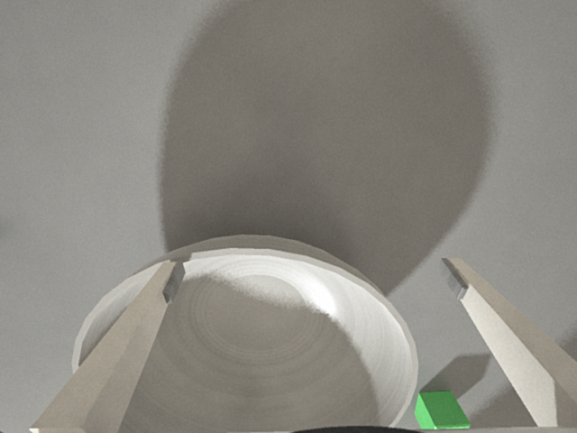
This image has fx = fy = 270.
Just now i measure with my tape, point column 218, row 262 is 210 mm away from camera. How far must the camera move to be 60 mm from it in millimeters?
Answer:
150 mm
